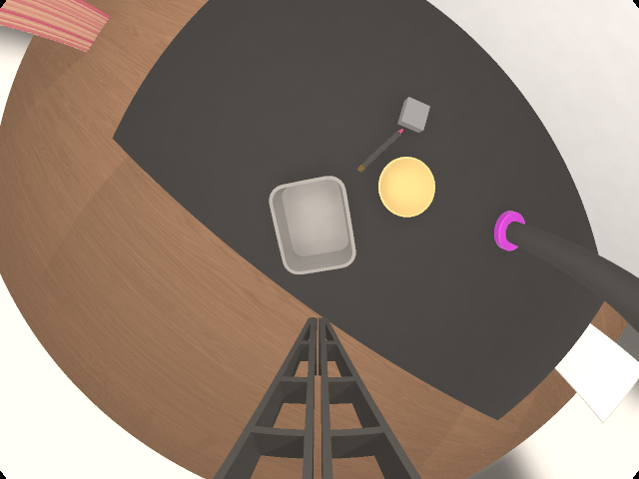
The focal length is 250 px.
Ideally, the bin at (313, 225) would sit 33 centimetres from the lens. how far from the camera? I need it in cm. 45.8
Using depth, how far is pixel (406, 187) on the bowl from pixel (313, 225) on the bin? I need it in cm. 19.1
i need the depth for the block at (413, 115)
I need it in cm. 37.6
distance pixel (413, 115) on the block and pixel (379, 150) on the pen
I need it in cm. 9.2
